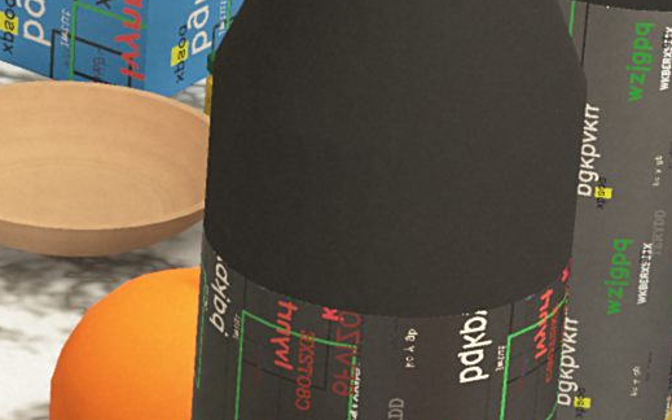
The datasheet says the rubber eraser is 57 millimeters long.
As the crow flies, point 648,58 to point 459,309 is 155 millimeters.
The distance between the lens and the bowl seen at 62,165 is 1381 millimeters.
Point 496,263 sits 991 millimeters from the camera.
